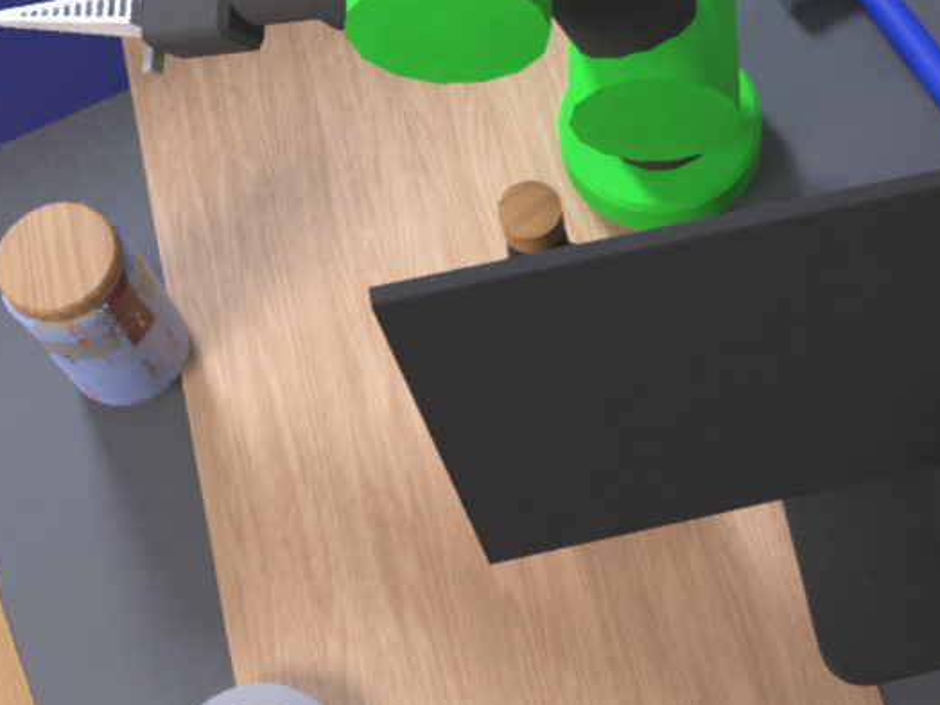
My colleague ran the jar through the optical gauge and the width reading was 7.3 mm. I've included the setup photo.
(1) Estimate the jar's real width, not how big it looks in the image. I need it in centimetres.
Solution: About 7.3 centimetres, going by the photo. Is 7.3 mm a typo?
